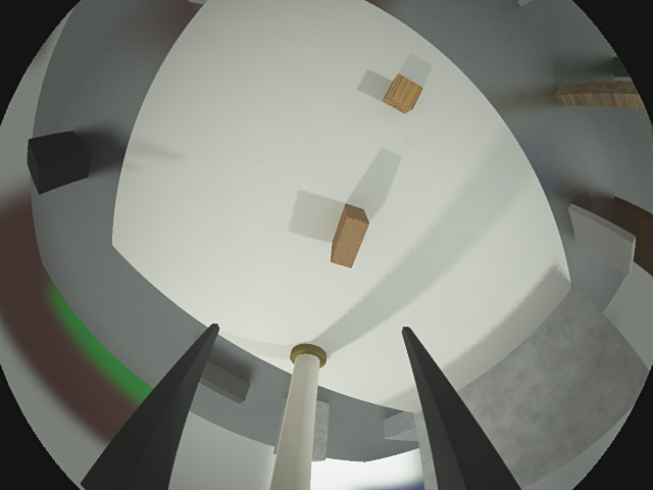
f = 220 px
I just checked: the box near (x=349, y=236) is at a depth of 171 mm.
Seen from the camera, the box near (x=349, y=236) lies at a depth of 171 mm.
